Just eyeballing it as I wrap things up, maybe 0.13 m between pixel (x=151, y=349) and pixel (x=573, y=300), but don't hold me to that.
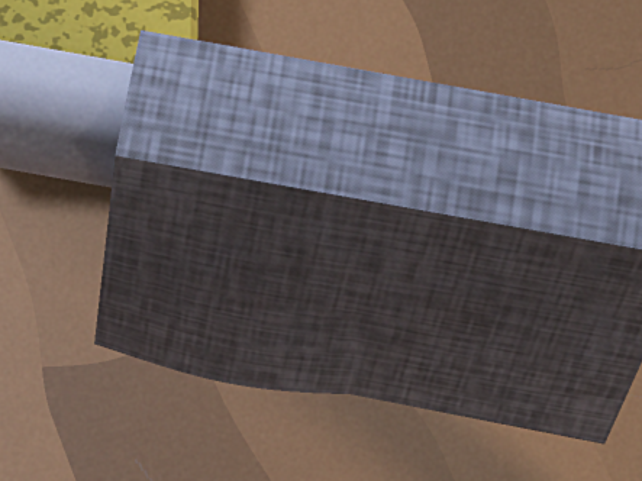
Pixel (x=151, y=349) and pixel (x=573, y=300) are 0.085 m apart.
